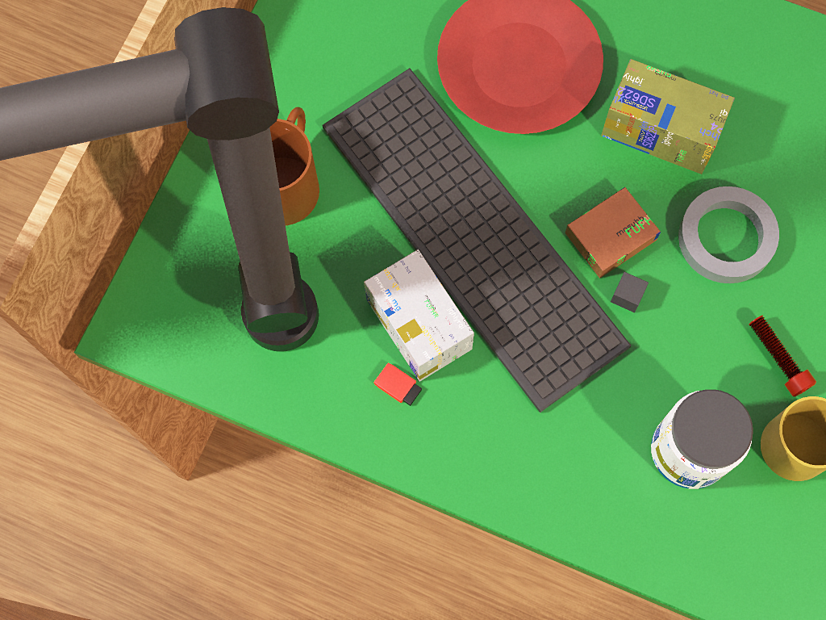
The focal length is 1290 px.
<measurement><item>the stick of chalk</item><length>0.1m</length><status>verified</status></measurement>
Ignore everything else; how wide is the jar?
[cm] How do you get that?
Depth ~ 132.2 cm
Edges: (672, 409), (732, 469)
Apparent size = sqrt((732 - 672)**2 + (469 - 409)**2) = 85 px
Actual size = depth * apparent size / focal length = 132.2 * 85 / 1290 = 8.7 cm
